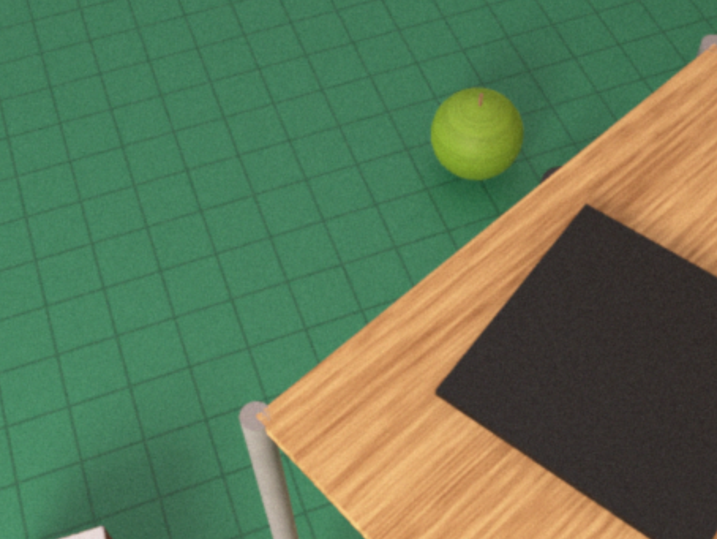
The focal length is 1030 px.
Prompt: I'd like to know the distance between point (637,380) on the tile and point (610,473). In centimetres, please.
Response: 3.5 centimeters.

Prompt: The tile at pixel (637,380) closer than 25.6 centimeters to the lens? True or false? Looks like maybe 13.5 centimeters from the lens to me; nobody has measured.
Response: False.

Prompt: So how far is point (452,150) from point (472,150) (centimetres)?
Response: 1.5 centimeters.

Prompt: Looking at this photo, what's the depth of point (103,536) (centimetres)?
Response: 53.1 centimeters.

